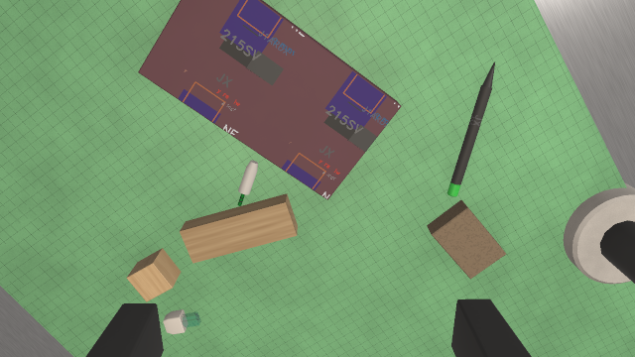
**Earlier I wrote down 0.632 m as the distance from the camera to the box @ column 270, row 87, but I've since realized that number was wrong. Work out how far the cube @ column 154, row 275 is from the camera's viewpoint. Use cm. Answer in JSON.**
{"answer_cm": 43.2}

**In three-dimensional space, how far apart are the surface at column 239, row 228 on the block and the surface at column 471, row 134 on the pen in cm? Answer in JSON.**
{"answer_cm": 21.7}

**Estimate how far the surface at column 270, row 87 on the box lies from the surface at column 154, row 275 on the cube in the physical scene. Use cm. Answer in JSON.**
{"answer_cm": 20}

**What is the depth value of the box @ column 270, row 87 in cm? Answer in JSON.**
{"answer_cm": 37.9}

